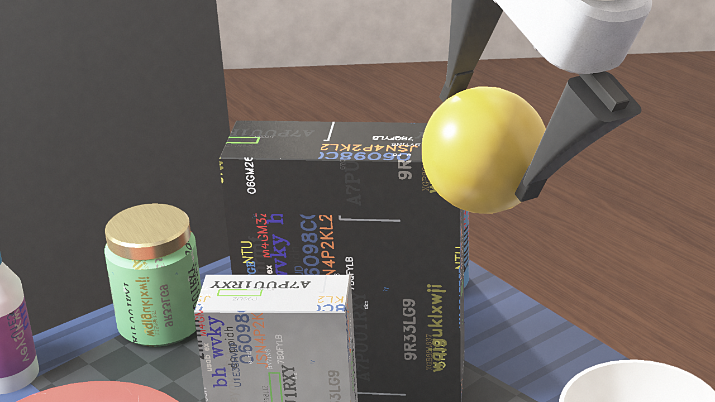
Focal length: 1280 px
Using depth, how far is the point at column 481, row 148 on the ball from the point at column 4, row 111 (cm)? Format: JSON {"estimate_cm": 75}
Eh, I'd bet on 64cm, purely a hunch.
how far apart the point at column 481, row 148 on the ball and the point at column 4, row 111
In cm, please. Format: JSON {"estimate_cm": 75}
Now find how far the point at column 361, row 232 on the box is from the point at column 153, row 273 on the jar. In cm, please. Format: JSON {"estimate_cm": 19.6}
